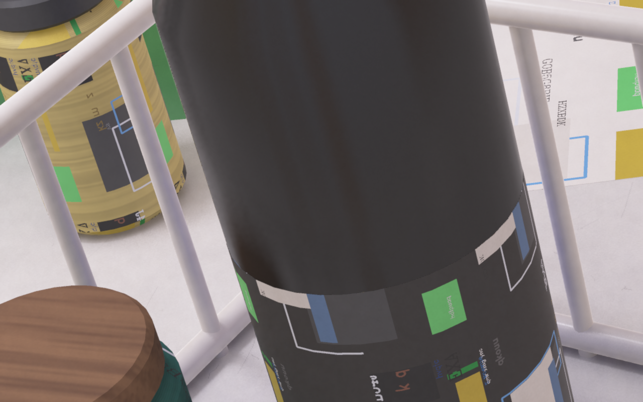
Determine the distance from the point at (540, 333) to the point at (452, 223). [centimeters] 6
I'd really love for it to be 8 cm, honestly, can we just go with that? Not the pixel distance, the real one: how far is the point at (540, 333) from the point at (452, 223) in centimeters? 6
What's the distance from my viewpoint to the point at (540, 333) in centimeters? 59.9
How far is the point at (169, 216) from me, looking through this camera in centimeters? 78.1
